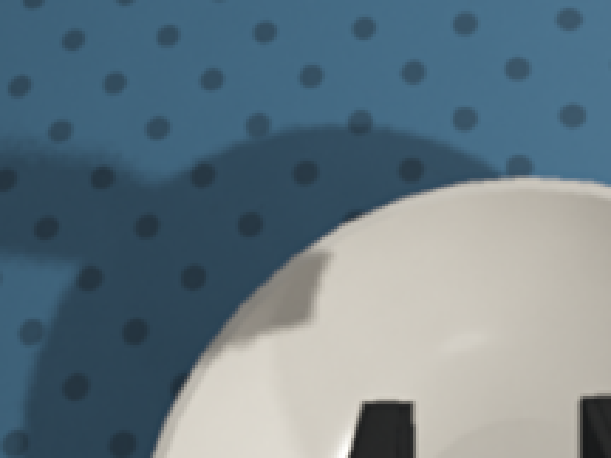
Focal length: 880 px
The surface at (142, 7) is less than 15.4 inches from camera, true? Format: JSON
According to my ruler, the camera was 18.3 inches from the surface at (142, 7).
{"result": false}

